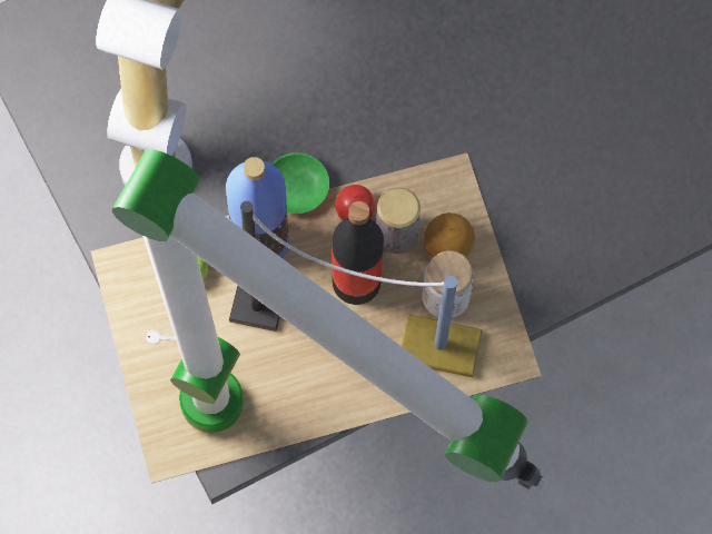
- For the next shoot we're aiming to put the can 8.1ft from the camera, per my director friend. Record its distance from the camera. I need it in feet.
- 10.2ft
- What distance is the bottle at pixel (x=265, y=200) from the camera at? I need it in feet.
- 9.8ft
